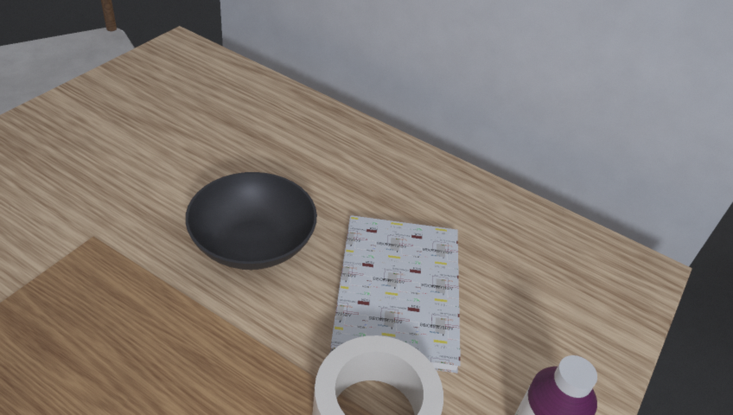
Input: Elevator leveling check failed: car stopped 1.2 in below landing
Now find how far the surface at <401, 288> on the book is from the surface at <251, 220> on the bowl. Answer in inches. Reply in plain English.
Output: Taking depth into account, the surface at <251, 220> on the bowl and the surface at <401, 288> on the book are 7.6 in apart.
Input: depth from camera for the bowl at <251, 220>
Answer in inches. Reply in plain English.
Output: The bowl at <251, 220> has a depth from the camera of 29.4 in.
